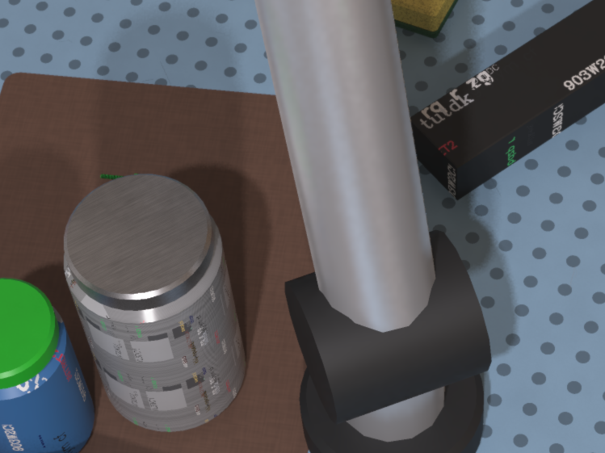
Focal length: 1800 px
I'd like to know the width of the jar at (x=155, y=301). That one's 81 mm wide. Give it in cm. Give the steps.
Physical size = 8.1 cm (given)
No estimate is needed, so the answer is 8.1 cm.
